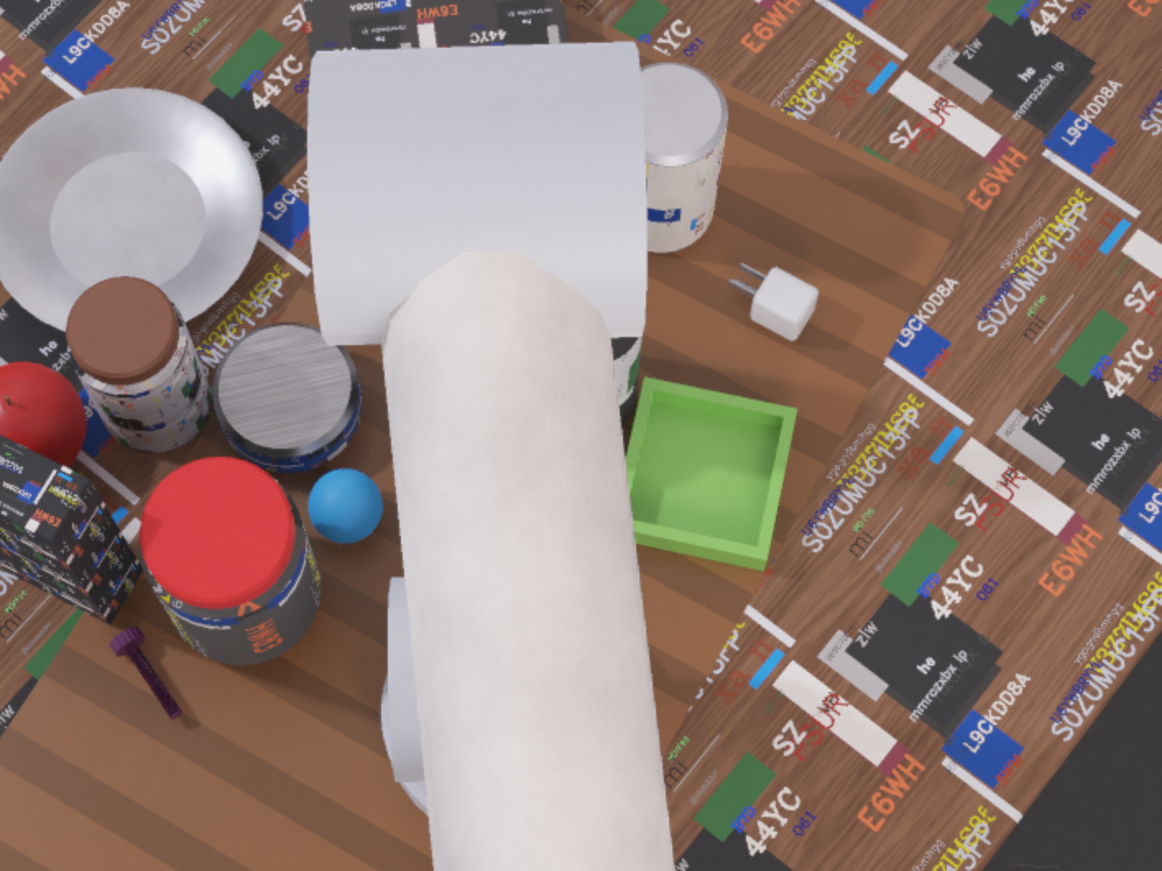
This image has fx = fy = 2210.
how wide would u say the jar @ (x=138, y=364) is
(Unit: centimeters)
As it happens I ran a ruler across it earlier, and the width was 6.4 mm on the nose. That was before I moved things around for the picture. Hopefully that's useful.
About 6.4 centimetres, going by the photo. Is 6.4 mm a typo?
